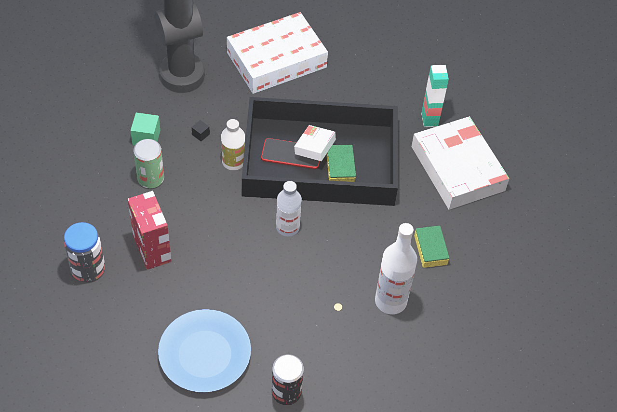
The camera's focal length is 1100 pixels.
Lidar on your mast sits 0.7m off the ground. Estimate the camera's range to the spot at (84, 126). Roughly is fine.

The range from the camera to the spot at (84, 126) is 2.8m.

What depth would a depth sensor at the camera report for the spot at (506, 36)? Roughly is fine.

The depth of the spot at (506, 36) is 3.1m.

